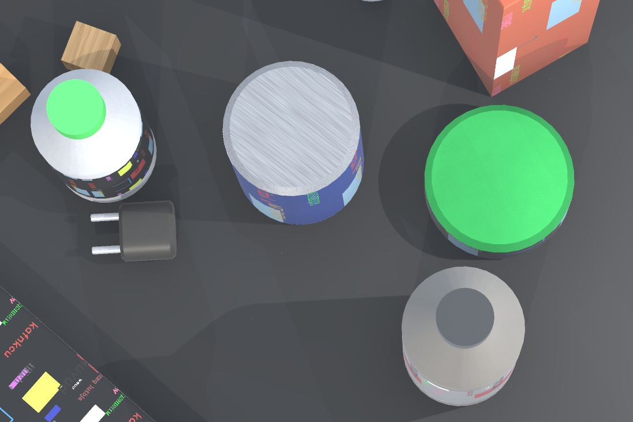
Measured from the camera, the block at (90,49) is 146 centimeters away.
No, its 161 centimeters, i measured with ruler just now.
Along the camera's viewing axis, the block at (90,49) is 161 centimeters out.
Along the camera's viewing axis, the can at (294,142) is 150 centimeters out.
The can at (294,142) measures 8 centimeters across.
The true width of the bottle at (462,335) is 7 centimeters.
